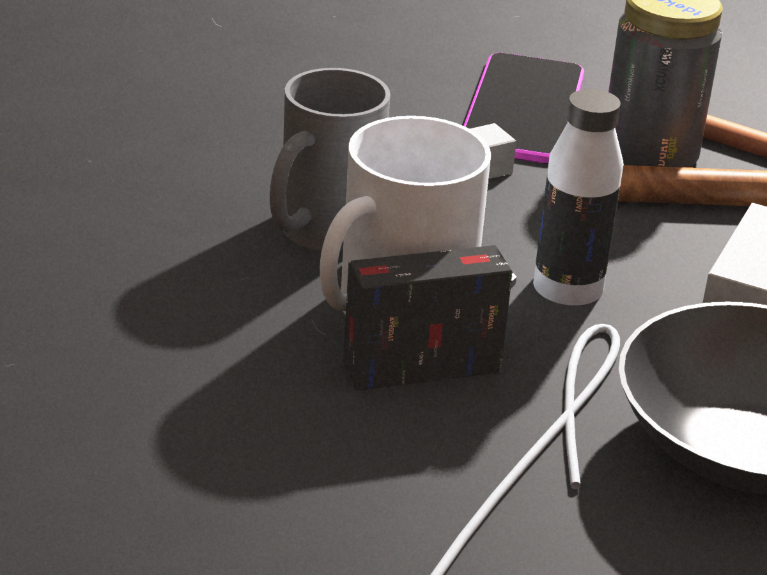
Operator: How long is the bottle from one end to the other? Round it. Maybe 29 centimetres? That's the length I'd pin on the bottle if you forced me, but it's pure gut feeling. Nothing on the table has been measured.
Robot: The overall length of the bottle works out to 14 centimetres.
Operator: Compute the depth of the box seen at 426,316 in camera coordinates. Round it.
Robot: The box seen at 426,316 sits 95 centimetres from the camera.
